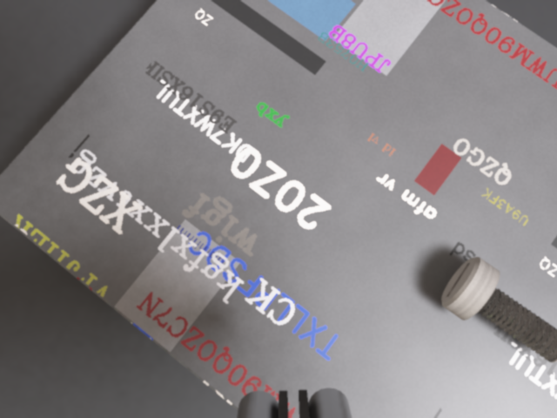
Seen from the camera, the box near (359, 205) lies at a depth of 17cm.
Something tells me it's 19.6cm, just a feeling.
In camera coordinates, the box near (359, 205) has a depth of 17cm.
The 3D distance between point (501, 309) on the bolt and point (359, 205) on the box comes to 5.5cm.
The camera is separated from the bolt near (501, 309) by 15cm.
